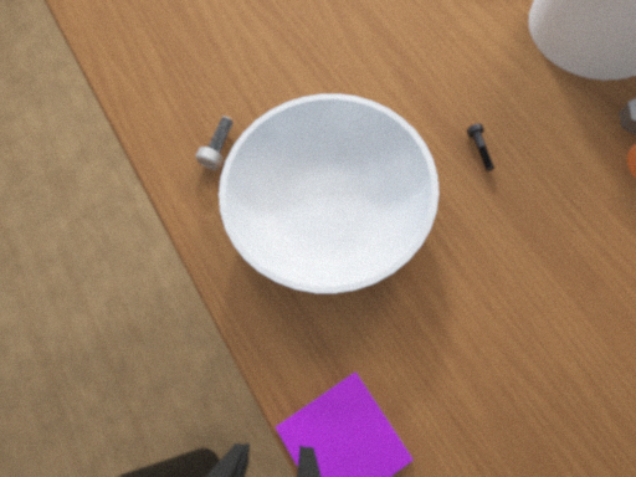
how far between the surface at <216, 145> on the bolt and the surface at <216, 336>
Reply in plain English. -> In the real scene, the surface at <216, 145> on the bolt and the surface at <216, 336> are separated by 96 cm, point to point.
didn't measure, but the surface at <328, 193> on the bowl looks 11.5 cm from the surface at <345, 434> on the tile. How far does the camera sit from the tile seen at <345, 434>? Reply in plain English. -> The camera is separated from the tile seen at <345, 434> by 21.3 cm.
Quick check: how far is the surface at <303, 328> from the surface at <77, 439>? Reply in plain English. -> The surface at <303, 328> and the surface at <77, 439> are 111.8 cm apart.
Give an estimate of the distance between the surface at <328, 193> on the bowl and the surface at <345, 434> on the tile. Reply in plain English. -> As the crow flies, the surface at <328, 193> on the bowl to the surface at <345, 434> on the tile is 12.6 cm.
